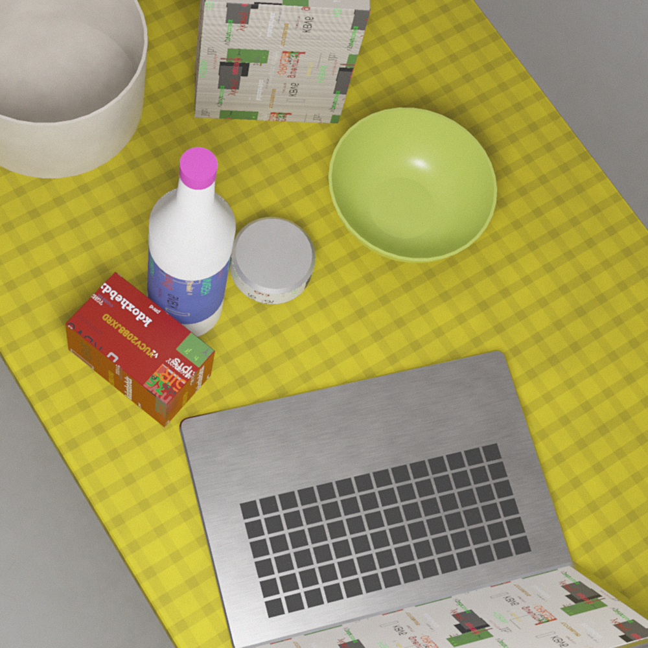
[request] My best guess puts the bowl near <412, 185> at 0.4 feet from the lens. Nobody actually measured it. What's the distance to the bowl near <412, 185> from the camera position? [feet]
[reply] 4.7
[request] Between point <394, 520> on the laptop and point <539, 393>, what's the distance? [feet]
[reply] 0.7
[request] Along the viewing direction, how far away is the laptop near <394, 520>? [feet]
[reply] 4.3
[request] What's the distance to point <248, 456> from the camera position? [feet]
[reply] 4.3
